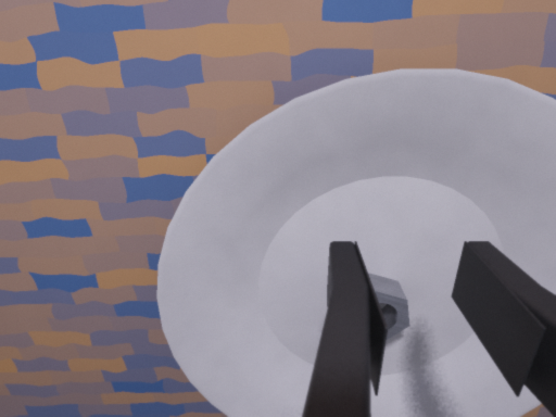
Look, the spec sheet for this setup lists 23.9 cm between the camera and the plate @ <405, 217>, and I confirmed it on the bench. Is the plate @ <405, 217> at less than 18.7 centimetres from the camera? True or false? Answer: False.
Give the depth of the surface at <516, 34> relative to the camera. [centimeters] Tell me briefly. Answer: 19.7 centimetres.
